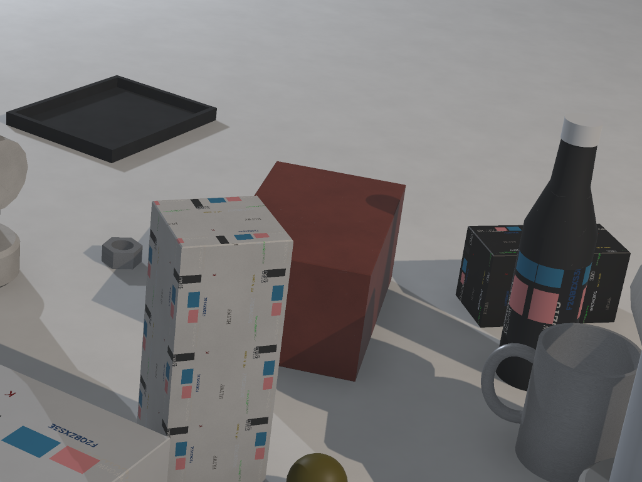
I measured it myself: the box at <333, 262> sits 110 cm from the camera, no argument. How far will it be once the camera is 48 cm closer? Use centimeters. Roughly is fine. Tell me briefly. That comes to 62 cm.
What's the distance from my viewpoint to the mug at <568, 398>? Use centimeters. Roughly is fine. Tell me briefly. The camera is 100 cm from the mug at <568, 398>.
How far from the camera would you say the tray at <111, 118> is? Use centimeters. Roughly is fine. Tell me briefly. 161 cm.
